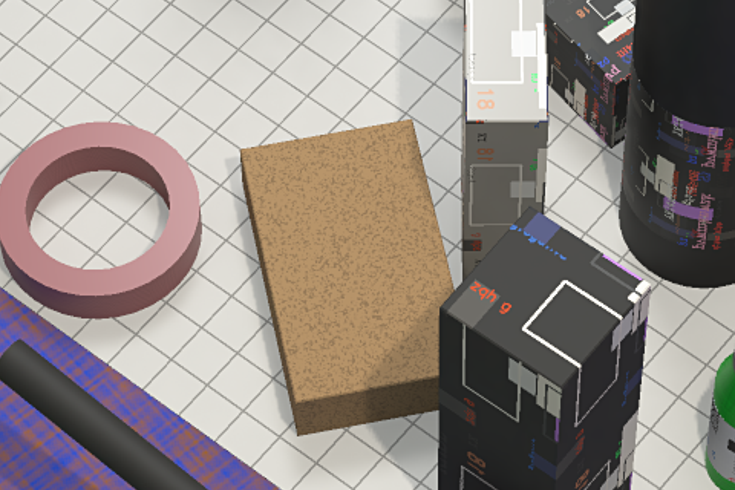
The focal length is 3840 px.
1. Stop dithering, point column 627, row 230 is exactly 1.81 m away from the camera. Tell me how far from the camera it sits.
1.81 m
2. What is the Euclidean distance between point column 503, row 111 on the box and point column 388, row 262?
0.14 m
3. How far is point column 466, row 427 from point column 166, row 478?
0.13 m
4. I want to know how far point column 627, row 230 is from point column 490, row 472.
0.19 m
